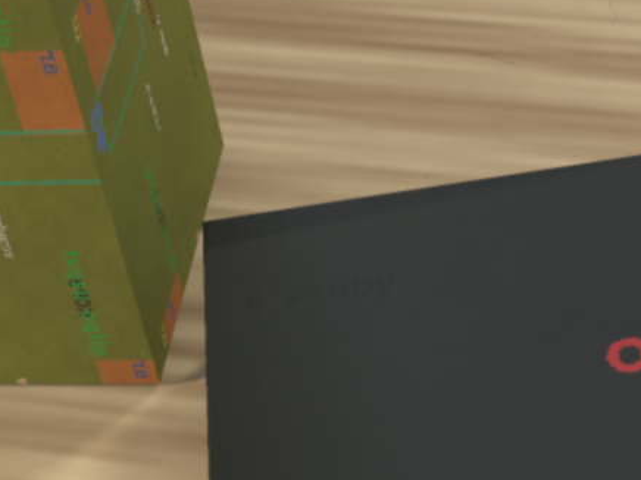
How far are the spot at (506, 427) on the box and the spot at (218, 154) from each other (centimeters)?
10.7 cm
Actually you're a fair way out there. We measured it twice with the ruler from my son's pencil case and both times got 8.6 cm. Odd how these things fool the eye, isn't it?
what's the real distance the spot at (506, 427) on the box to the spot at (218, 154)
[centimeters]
8.6 cm
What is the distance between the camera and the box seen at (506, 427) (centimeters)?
27 cm
